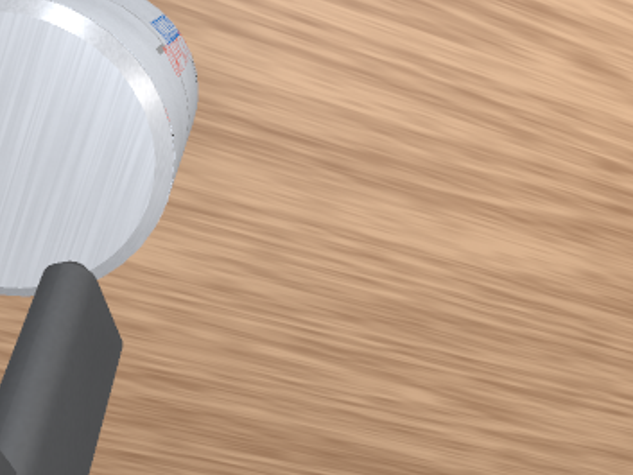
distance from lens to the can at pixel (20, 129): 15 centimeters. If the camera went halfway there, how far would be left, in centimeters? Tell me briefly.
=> Going by the figure you gave, it's 7.5 centimeters.
